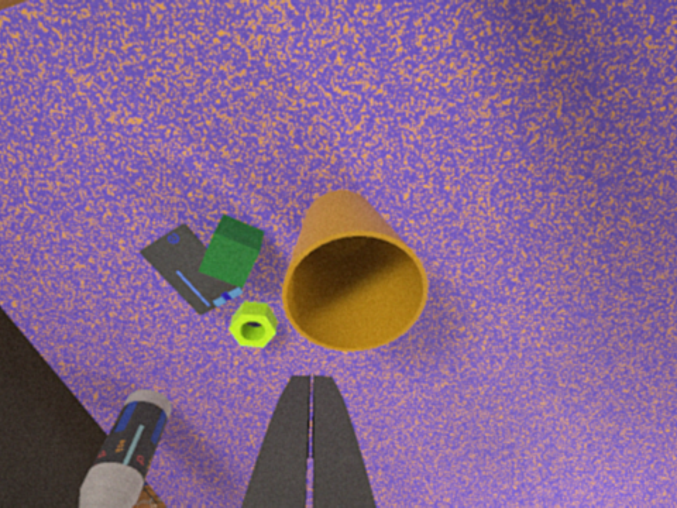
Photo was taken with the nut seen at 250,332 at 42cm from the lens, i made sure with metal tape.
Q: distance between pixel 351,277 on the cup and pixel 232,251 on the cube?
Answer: about 11.6cm
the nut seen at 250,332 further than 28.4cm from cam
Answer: yes
